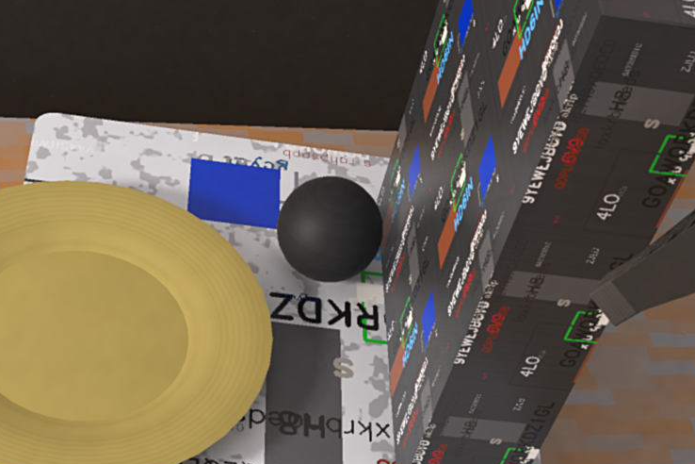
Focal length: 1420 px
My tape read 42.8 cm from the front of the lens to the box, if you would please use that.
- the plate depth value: 58.1 cm
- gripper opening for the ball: 4.5 cm
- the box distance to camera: 42.8 cm
